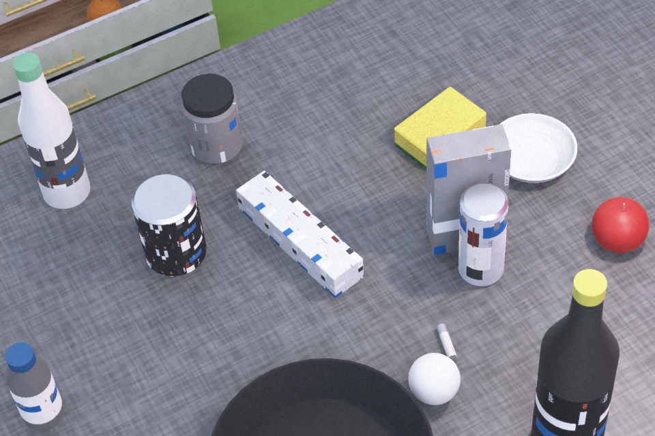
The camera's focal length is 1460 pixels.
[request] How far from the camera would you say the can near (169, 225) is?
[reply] Approx. 1.65m
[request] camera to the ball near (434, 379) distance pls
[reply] Approx. 1.57m
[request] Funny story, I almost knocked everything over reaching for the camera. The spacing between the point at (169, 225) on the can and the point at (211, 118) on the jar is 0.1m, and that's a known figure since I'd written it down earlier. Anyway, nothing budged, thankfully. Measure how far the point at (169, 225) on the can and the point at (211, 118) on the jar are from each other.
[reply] 0.1m
